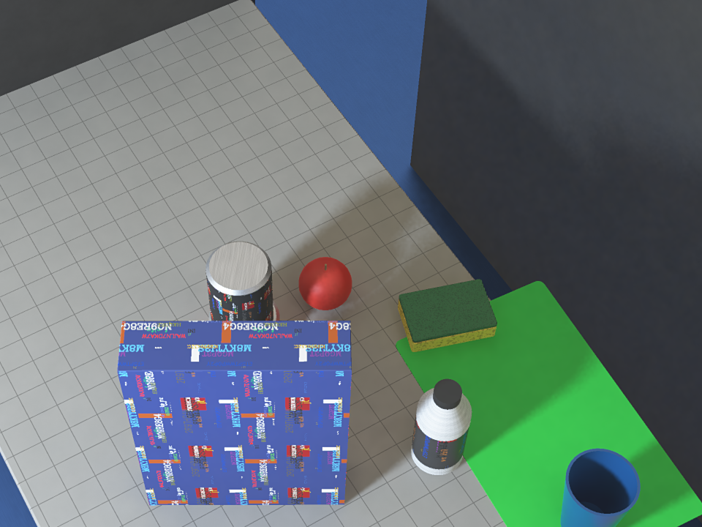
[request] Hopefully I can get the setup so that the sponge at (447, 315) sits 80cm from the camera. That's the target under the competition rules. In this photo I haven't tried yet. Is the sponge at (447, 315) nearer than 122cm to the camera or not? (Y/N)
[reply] N.
